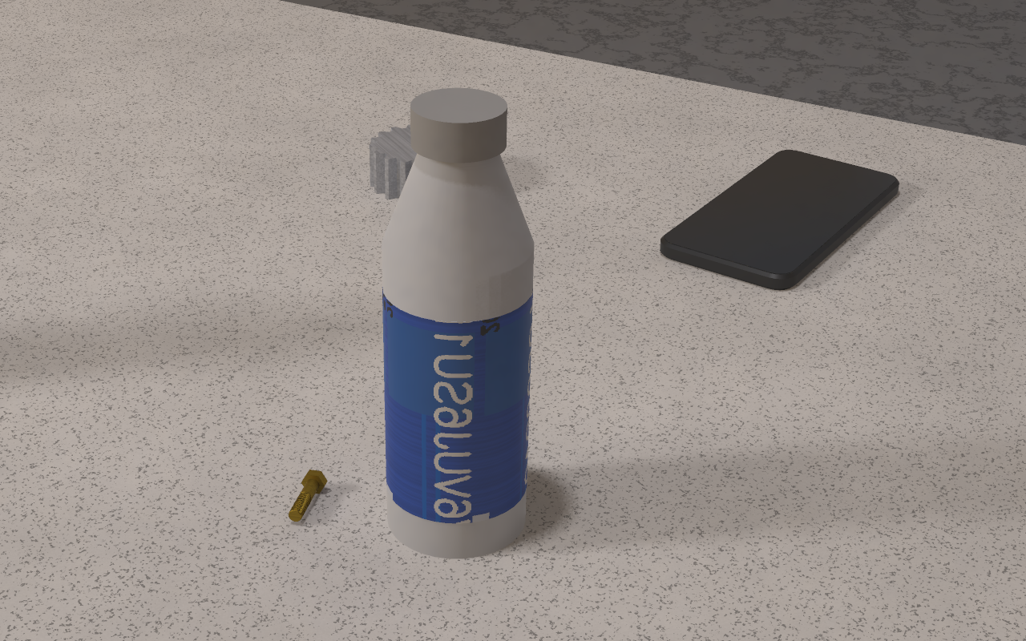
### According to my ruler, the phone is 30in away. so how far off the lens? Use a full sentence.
The distance between the lens and the phone is 30in.

